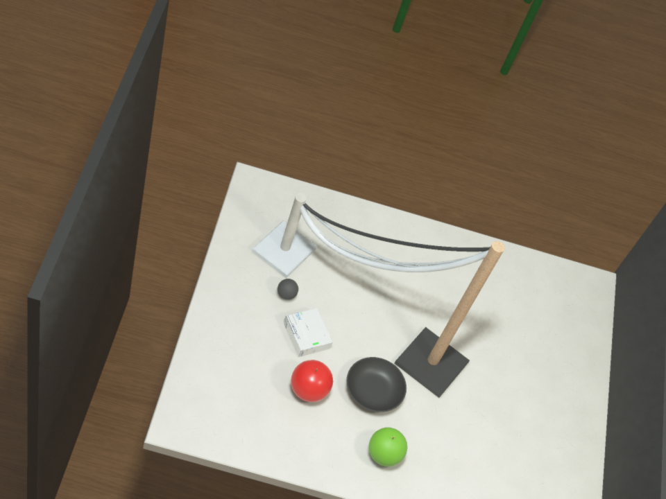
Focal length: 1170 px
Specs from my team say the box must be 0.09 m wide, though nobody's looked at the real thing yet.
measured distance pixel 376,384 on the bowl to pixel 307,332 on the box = 0.17 m
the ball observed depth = 2.33 m
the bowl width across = 0.12 m
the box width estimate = 0.07 m
